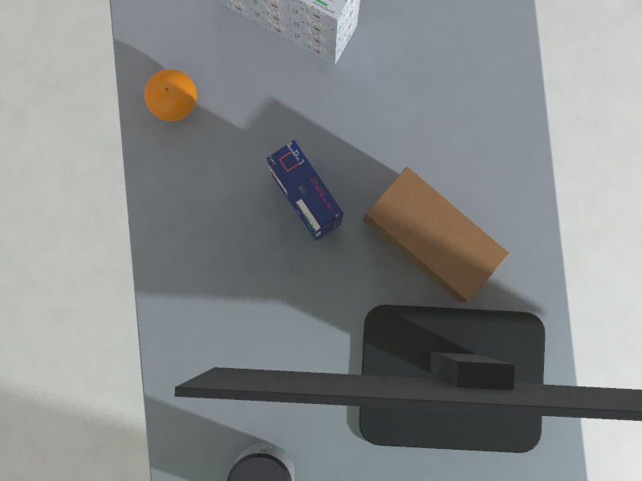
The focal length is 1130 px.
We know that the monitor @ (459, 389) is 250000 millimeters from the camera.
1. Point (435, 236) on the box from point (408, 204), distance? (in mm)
Approximately 47 millimeters.
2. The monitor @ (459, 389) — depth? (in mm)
250000 millimeters can't be right. It looks like about 1094 millimeters.
